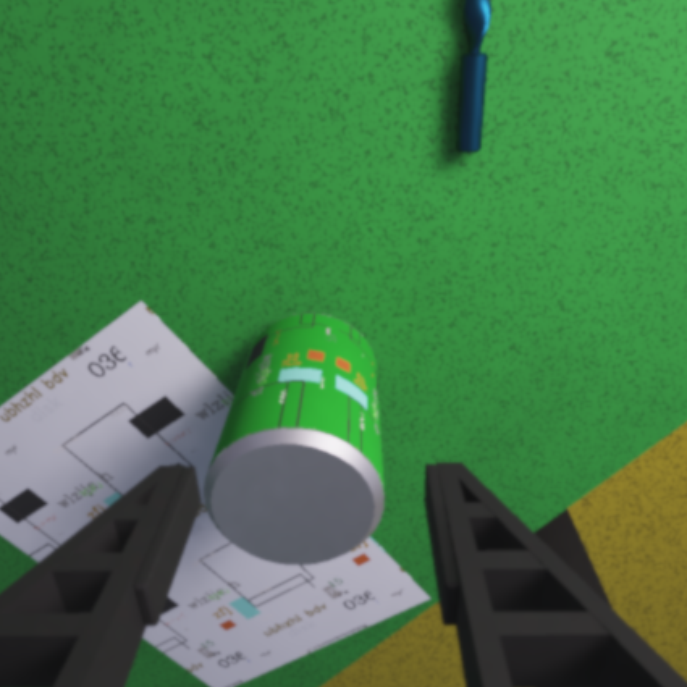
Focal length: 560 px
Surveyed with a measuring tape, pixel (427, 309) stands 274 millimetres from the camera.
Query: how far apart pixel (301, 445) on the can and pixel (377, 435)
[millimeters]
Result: 43 millimetres
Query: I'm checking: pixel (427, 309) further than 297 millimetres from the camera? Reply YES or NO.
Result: NO
